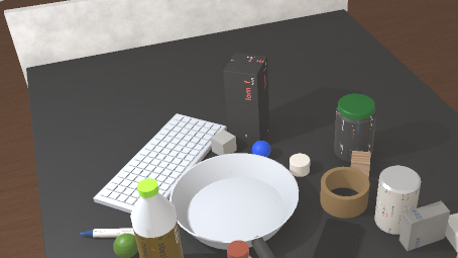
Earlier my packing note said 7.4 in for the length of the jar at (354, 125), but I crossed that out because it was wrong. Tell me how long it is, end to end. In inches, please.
4.6 in.

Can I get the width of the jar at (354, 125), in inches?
3.1 in.

